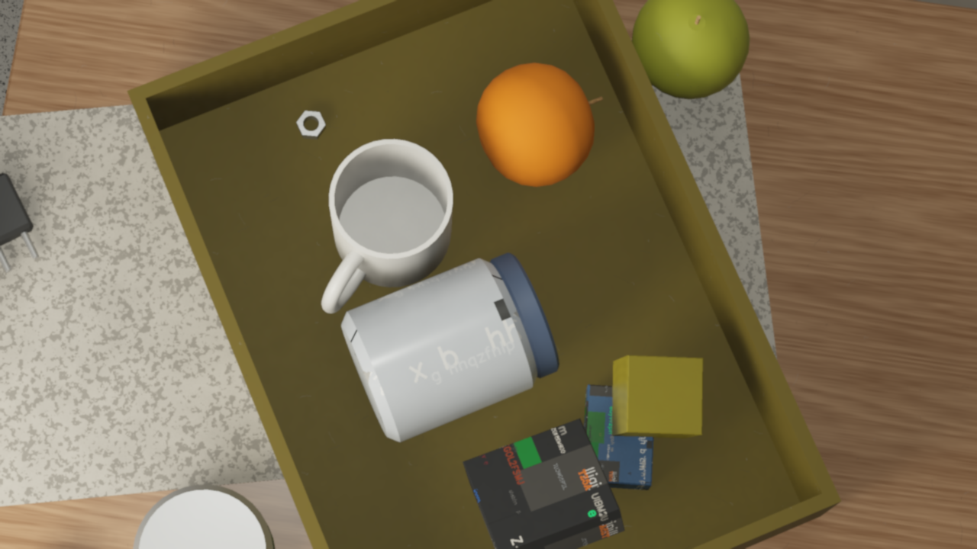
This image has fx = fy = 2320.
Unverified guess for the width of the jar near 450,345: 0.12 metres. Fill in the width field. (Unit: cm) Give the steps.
Depth ≈ 138.6 cm
Endpoints: (361, 381), (542, 308)
Apparent size = √((542 − 361)² + (381 − 308)²) = 195 px
Physical size = depth × apparent size / focal length = 138.6 × 195 / 2320 = 11.6 cm
